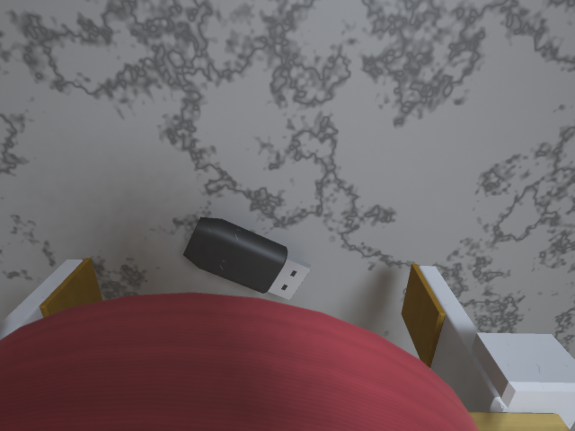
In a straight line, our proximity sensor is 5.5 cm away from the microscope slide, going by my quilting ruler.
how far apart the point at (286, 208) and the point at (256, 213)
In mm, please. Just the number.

9

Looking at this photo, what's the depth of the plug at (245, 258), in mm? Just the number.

103

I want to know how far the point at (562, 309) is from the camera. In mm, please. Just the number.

128

